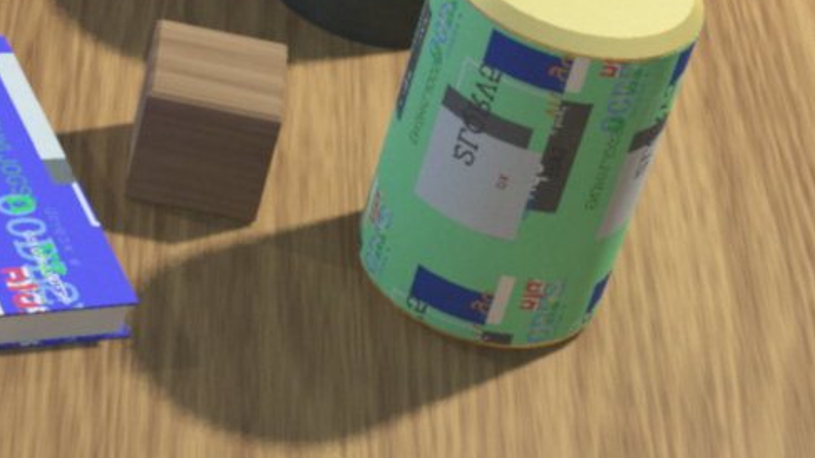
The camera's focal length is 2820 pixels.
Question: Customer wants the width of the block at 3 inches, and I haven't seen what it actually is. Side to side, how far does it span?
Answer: 1.6 inches.

